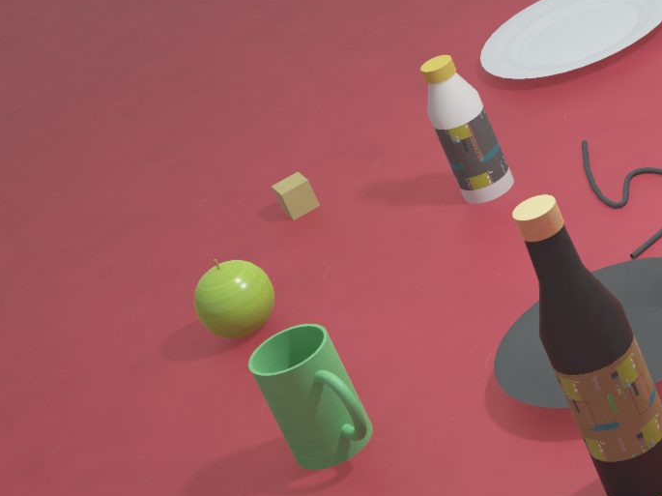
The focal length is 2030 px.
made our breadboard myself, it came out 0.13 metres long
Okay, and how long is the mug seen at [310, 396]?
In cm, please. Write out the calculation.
Depth ≈ 160.2 cm
Endpoints: (279, 332), (343, 461)
Apparent size = sqrt((343 - 279)^2 + (461 - 332)^2) = 144 px
True size = depth * apparent size / focal length = 160.2 * 144 / 2030 = 11.4 cm
